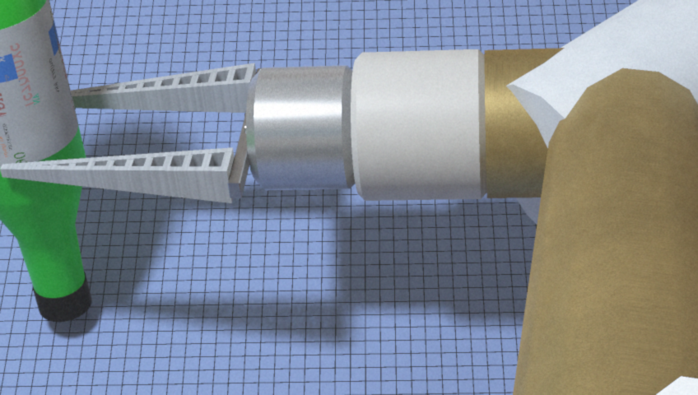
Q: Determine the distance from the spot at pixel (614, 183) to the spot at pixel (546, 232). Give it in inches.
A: I get 1.2 inches.
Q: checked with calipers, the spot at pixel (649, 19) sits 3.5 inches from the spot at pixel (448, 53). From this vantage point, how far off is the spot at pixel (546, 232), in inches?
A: 18 inches.
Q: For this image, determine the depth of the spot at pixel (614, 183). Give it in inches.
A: 17.9 inches from the camera.
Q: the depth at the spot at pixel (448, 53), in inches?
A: Depth: 23.7 inches.
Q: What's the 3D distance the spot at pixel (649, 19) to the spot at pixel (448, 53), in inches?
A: I get 3.5 inches.
